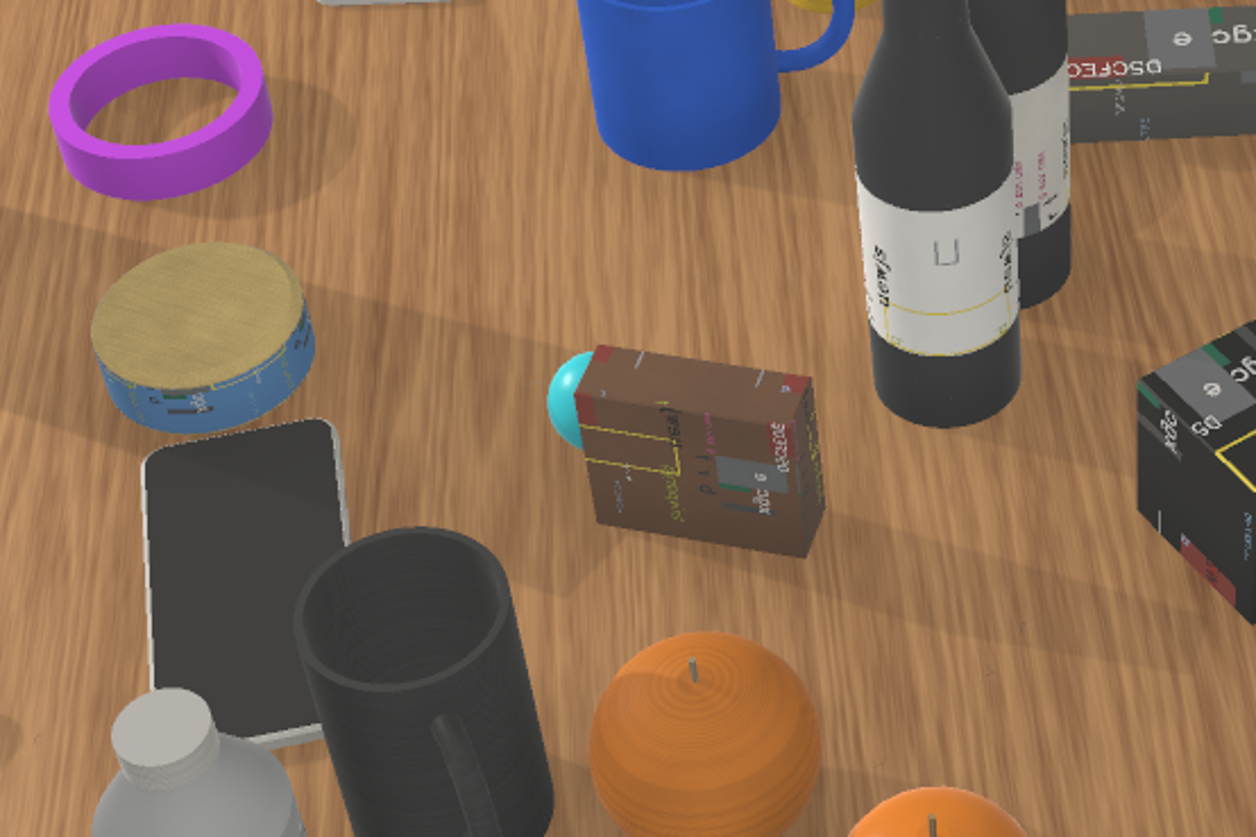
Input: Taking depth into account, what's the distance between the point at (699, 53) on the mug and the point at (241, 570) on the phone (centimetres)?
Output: about 29.3 cm
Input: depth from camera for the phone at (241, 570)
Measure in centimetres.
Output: about 112.3 cm
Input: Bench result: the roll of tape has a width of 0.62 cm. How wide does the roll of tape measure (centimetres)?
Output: It looks closer to 9.2 cm, so I'd double-check that 0.62 cm.
